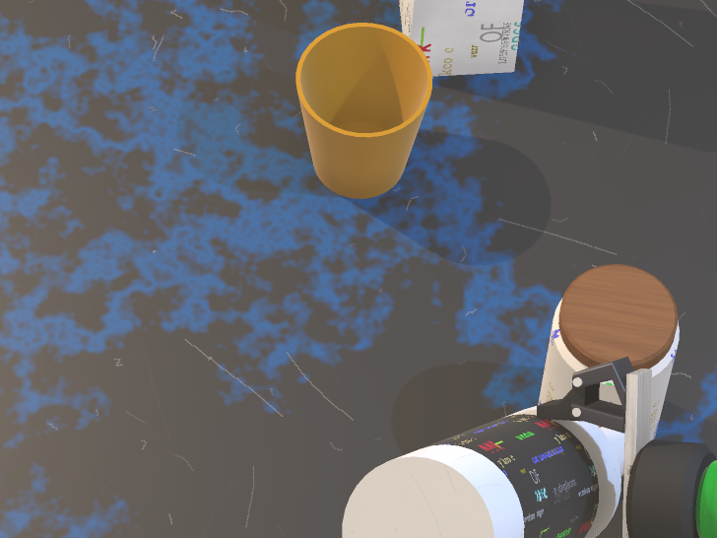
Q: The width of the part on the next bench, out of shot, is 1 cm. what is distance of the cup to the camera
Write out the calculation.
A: True size ≈ 8.4 cm
Edges: (305, 122), (430, 95)
Size in pixels = √((430 − 305)² + (122 − 95)²) = 128 px
Focal length ≈ 3260 px
Depth = focal length × true size ÷ size in pixels = 3260 × 8.4 ÷ 128 = 213.9 cm
